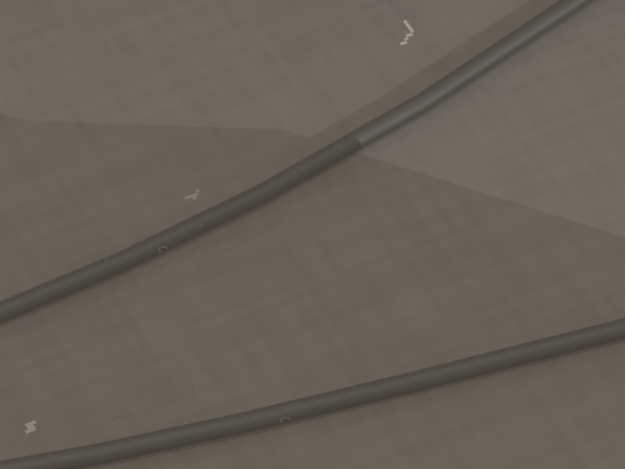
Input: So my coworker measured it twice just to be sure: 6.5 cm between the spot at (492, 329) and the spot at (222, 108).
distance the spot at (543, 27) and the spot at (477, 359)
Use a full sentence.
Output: Measured point to point, the spot at (543, 27) and the spot at (477, 359) are 7.7 cm apart.
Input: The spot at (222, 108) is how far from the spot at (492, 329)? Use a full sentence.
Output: Going straight from the spot at (492, 329) to the spot at (222, 108) covers 6.5 cm.
